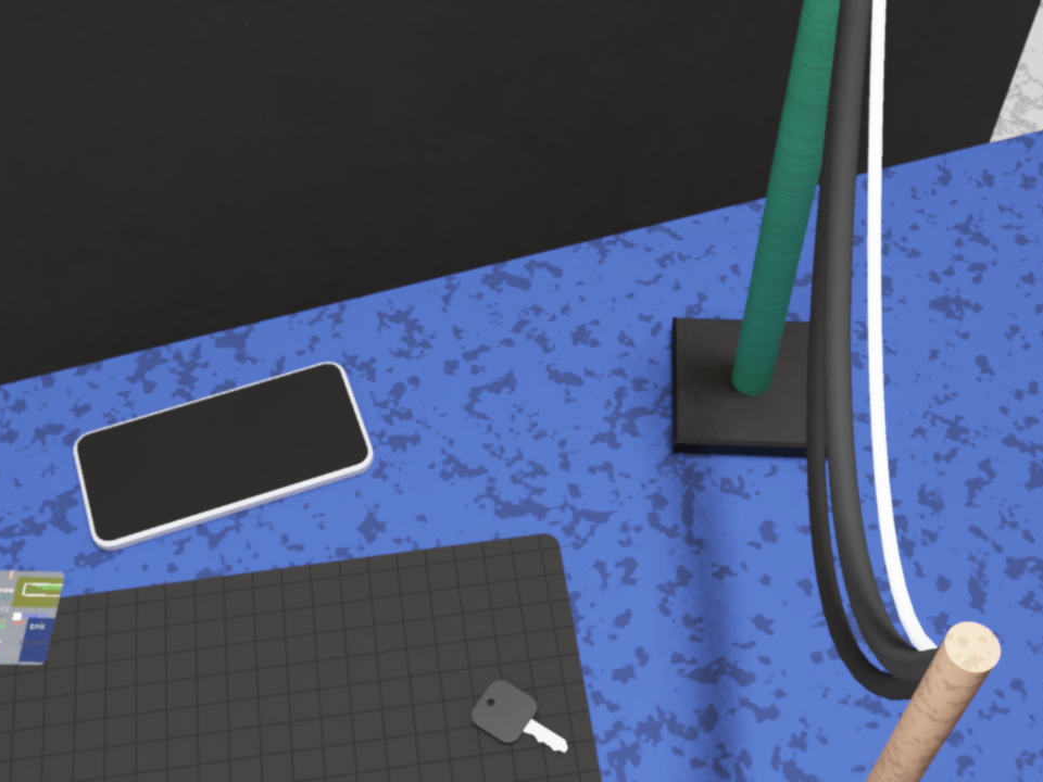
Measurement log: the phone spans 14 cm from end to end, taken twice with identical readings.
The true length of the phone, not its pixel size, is 14 cm.
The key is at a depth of 64.8 cm.
